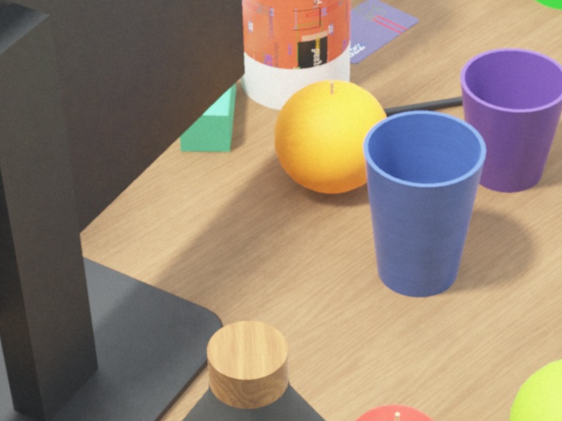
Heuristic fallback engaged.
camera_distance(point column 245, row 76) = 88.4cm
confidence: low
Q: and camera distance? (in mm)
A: 1190 mm
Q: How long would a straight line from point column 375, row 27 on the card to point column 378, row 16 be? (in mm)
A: 18 mm
